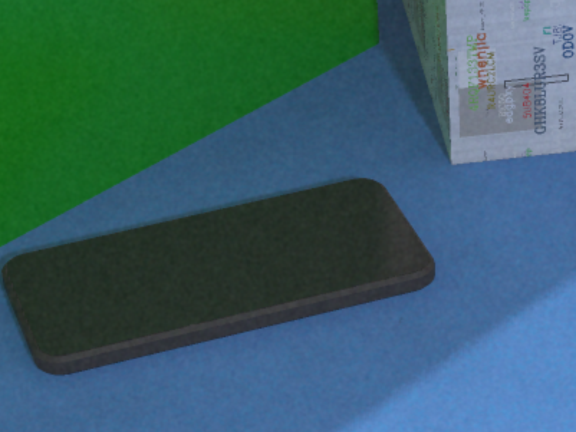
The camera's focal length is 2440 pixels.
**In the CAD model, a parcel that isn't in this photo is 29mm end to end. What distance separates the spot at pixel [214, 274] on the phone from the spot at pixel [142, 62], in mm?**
Roughly 102mm.

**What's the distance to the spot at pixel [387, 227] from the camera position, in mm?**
Somewhere near 891mm.

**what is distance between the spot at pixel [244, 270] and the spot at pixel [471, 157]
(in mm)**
Estimated: 115mm.

